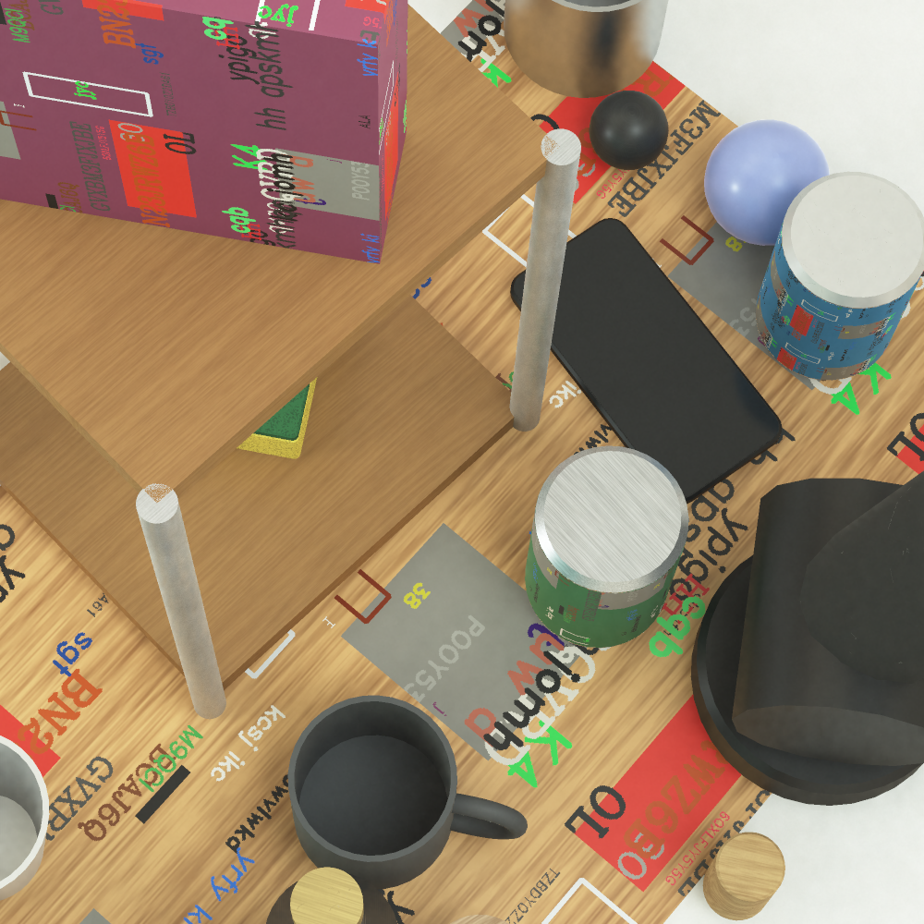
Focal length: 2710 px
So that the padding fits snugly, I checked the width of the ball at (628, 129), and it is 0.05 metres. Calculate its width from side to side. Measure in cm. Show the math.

Physical size ~ 5.0 cm, as given
So the width is 5.0 cm.
